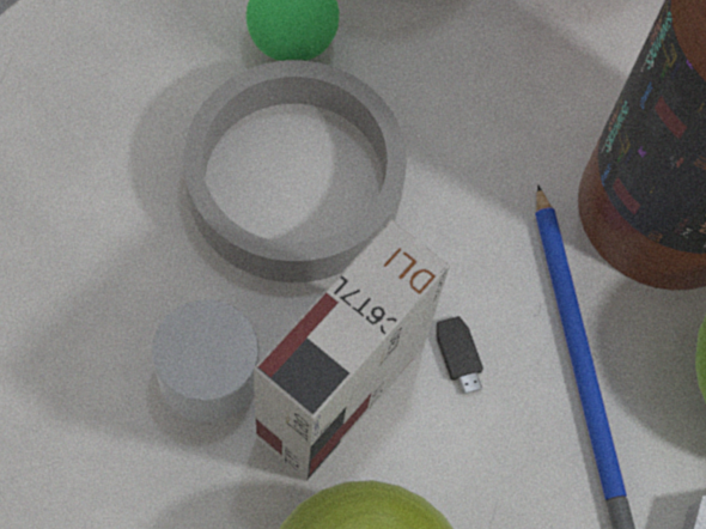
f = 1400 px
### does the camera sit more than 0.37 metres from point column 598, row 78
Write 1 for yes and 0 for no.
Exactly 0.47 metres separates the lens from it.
1

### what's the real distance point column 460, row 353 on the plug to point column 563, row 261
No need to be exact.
About 0.04 metres

